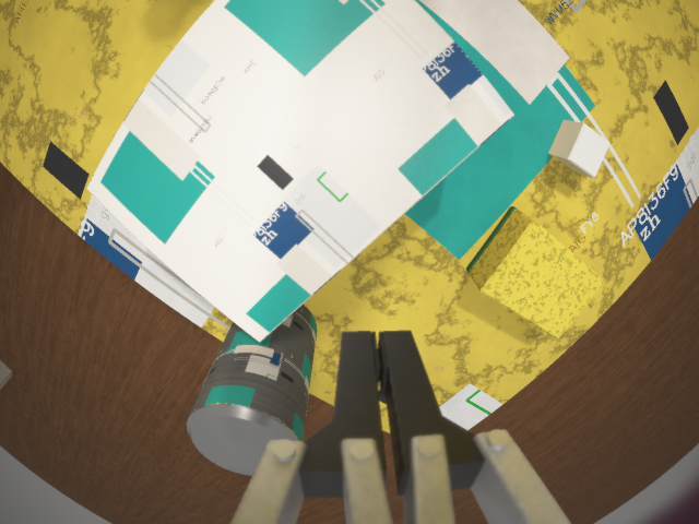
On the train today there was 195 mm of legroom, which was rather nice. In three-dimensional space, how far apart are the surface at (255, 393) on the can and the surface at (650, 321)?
~1882 mm
